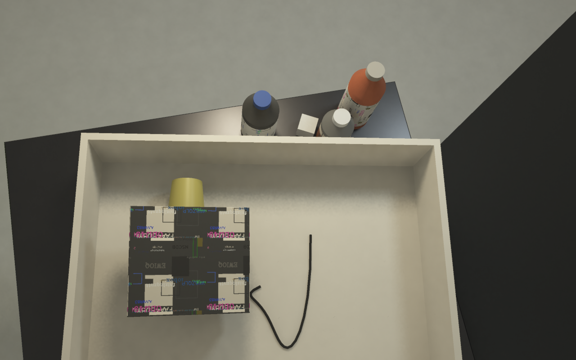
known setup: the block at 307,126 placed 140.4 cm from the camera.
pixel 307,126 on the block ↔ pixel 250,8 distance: 143.3 cm
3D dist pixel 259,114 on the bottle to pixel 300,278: 38.6 cm
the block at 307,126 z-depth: 140.4 cm
